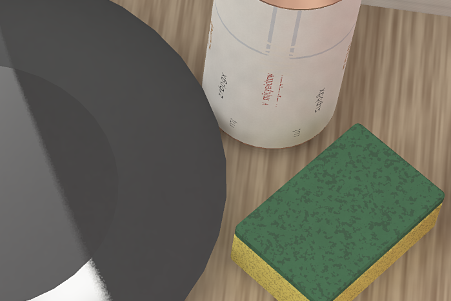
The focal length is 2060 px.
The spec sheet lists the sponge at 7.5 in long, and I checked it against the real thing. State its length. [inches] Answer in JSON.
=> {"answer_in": 7.5}
